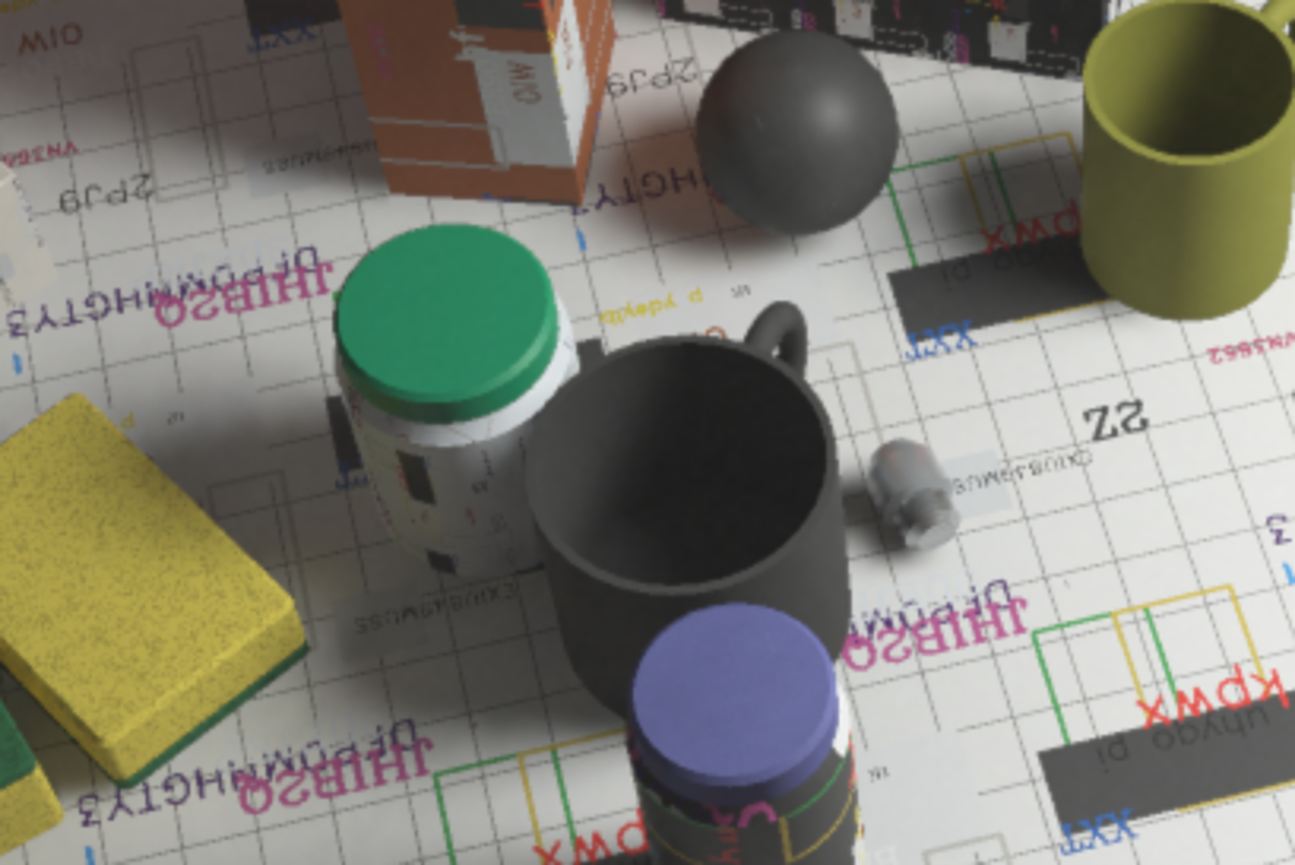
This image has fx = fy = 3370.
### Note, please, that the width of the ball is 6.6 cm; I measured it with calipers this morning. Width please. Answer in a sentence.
Width-wise, the ball comes in at 6.6 cm.

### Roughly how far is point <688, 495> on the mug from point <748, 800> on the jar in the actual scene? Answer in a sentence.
Going straight from point <688, 495> on the mug to point <748, 800> on the jar covers 21.3 cm.

